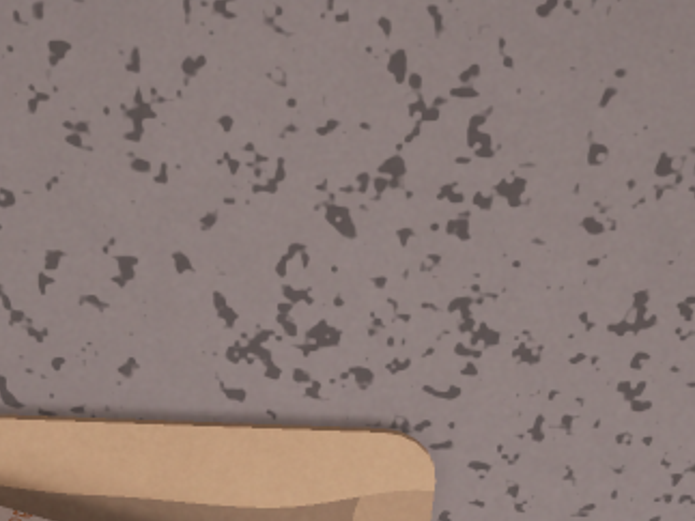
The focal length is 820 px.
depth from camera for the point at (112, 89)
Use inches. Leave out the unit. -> 6.4
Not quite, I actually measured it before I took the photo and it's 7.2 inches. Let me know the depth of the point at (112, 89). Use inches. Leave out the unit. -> 7.2
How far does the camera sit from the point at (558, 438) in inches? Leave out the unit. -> 8.5
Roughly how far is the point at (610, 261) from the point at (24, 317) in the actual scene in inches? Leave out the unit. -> 5.7
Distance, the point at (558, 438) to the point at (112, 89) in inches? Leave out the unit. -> 5.6
